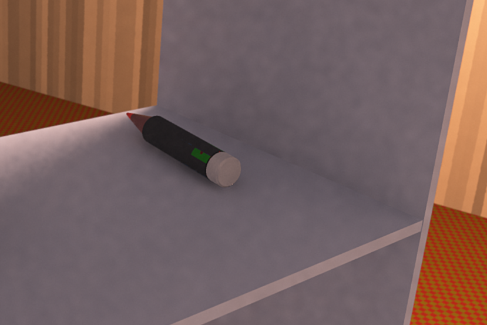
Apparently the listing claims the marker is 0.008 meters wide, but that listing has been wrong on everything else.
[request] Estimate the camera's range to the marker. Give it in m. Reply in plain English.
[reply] The depth is 0.463 meters.
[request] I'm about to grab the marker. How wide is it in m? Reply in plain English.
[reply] roughly 0.016 meters
